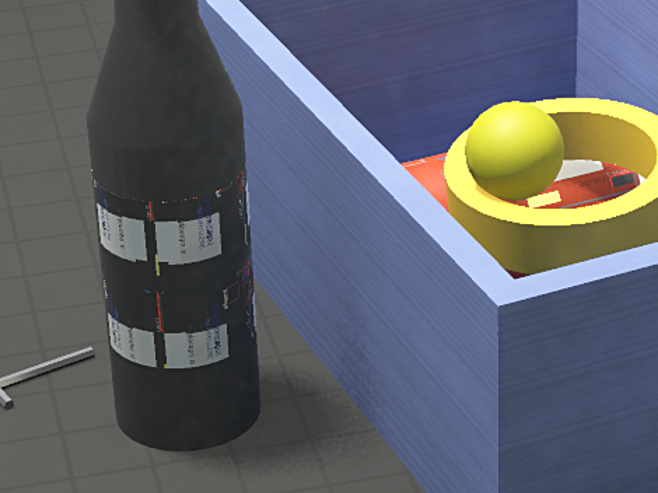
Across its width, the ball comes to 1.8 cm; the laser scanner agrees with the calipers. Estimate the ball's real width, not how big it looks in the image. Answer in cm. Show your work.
Actual span ≈ 1.8 cm (given)
No estimate is needed, so the answer is 1.8 cm.
